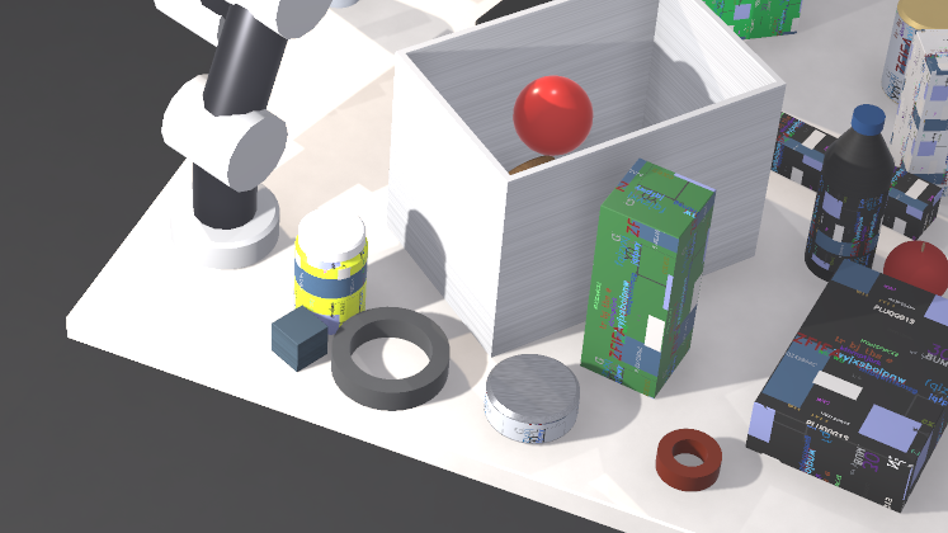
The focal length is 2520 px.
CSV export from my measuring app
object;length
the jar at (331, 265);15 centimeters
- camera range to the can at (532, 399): 281 centimeters
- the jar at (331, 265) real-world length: 15 centimeters
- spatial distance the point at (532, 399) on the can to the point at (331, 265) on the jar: 27 centimeters
